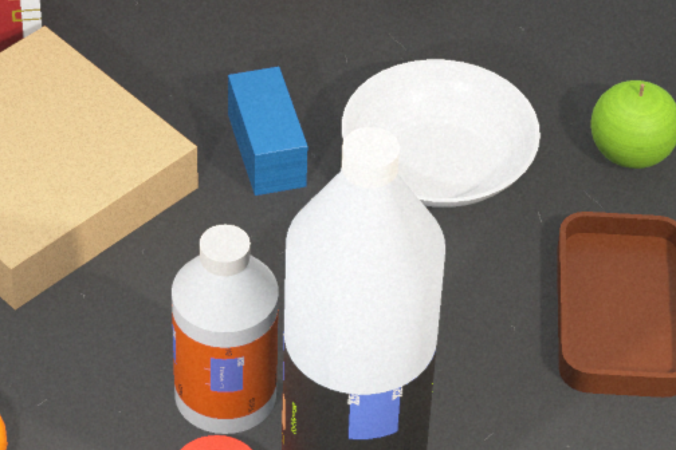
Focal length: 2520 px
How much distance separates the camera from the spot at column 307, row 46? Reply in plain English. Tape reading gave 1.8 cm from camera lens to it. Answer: About 1.83 m, going by the photo. Is 1.8 cm a typo?
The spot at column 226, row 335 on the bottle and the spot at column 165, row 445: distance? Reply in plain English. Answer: Roughly 0.11 m.
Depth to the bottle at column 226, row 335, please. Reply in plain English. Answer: The bottle at column 226, row 335 sits about 1.52 m away.
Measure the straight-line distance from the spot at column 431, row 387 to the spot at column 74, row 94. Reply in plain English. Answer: About 0.4 m, straight-line.
